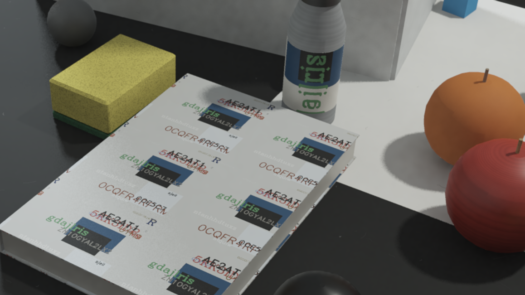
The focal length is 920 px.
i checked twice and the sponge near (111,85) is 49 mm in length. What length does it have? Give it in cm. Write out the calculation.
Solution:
Physical size: about 4.9 cm (given)
No estimate is needed, so the answer is 4.9 cm.
